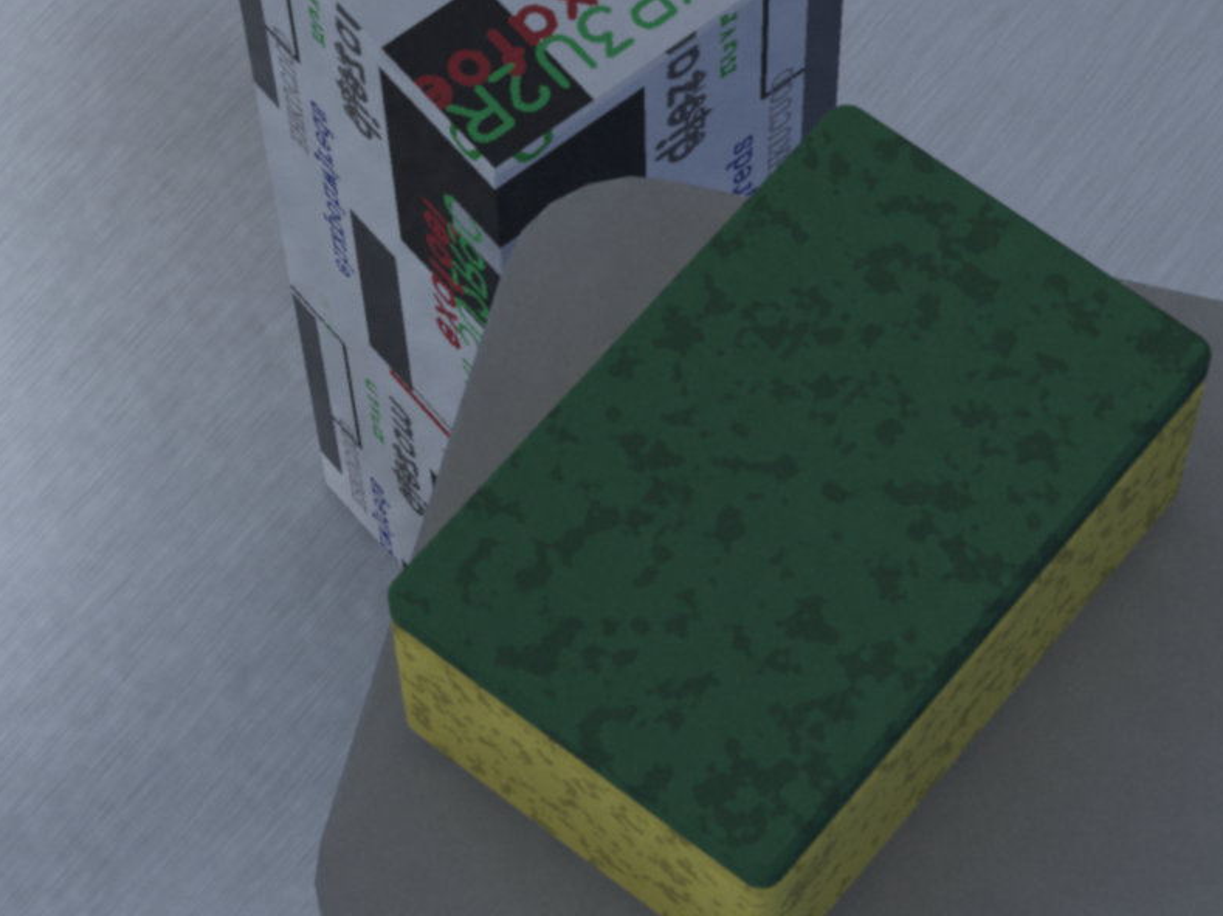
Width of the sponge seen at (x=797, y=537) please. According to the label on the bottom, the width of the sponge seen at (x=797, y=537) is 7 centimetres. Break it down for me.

True size ≈ 7.0 cm (from the question)
Answer: 7.0 cm
